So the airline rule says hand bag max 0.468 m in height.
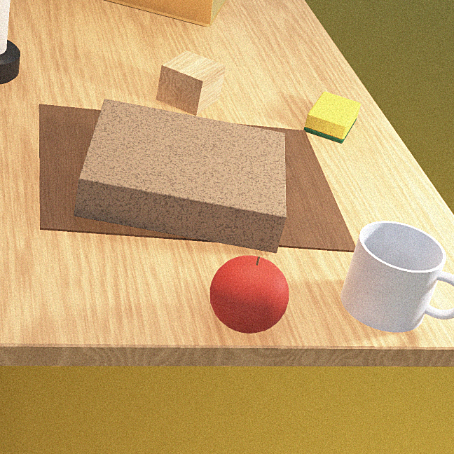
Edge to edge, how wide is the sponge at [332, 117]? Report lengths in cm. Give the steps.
Distance ≈ 138.0 cm
Opposite edges: (310, 109), (353, 124)
Apparent size = √((353 − 310)² + (124 − 109)²) = 46 px
Focal length ≈ 1020 px
Physical size = distance × apparent size ÷ focal length = 138.0 × 46 ÷ 1020 = 6.2 cm
